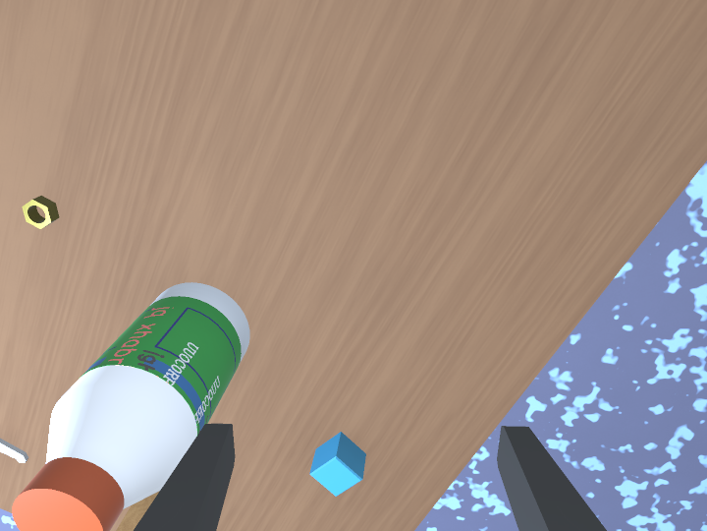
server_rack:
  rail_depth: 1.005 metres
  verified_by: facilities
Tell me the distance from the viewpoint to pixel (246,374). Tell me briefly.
The camera sees pixel (246,374) at a depth of 0.288 metres.
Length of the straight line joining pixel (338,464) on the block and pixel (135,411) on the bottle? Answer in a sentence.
Taking depth into account, pixel (338,464) on the block and pixel (135,411) on the bottle are 0.124 metres apart.
